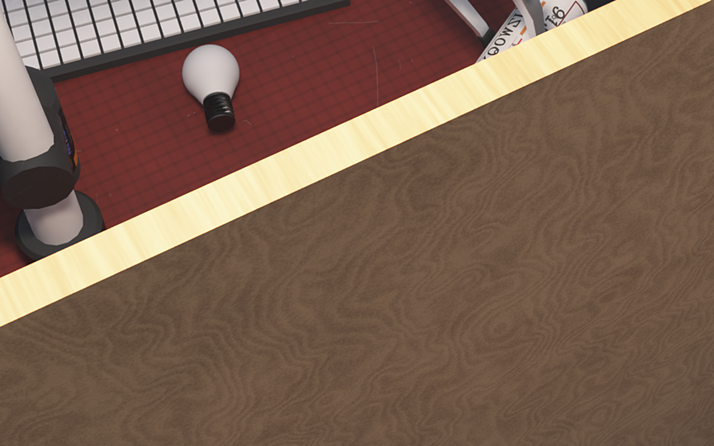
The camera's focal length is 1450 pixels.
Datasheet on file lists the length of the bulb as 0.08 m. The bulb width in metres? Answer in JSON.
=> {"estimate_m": 0.04}
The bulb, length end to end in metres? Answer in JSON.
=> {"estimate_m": 0.08}
